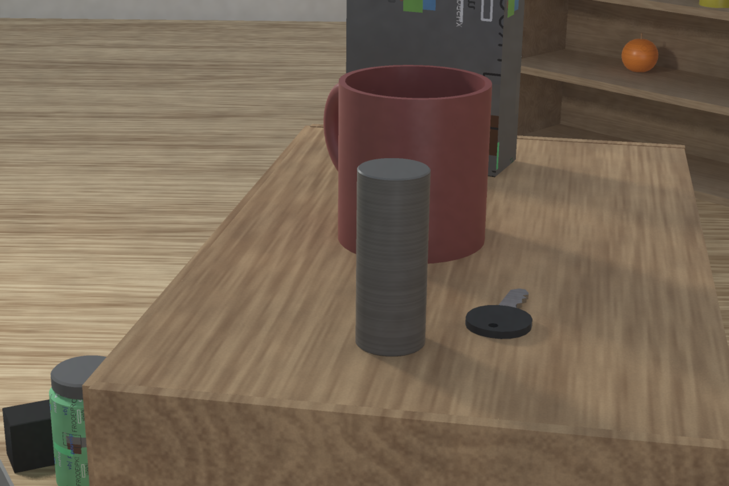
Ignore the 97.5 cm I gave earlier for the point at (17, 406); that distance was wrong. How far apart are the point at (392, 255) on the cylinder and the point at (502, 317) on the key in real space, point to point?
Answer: 6.7 cm.
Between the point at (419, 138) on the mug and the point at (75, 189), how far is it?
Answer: 150 cm.
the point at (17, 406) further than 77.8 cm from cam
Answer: Yes.
